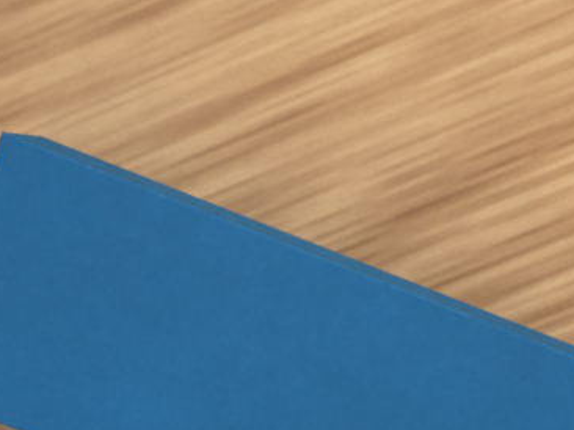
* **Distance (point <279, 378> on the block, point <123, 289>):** 0.039 m.
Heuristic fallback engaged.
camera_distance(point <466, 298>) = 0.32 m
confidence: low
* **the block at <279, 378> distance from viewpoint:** 0.167 m.
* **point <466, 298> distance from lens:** 0.199 m.
